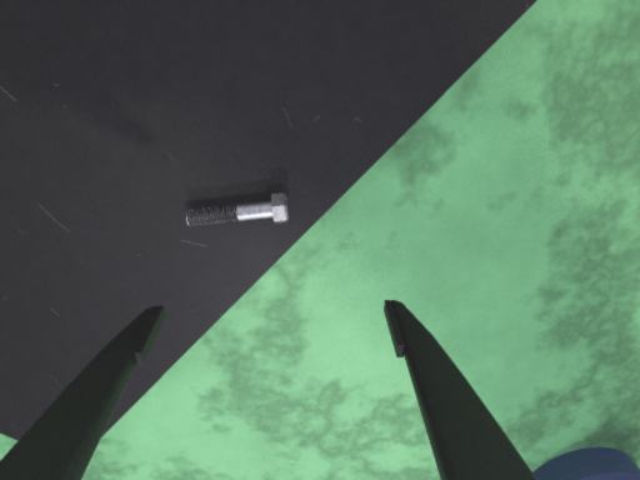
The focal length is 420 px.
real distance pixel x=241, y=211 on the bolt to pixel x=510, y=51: 134 mm.
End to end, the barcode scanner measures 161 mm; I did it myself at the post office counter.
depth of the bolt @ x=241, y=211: 189 mm.
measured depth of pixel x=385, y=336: 243 mm.
